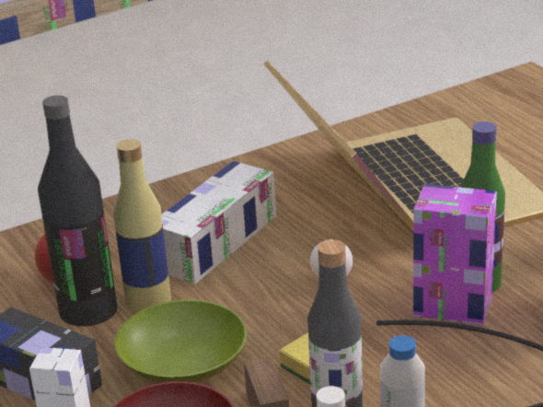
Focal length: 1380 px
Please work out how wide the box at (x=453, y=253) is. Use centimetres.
approximately 10 cm

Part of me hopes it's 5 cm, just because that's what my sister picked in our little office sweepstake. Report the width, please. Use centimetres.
approximately 10 cm

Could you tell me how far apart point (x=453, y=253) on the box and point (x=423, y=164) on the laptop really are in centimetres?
approximately 41 cm

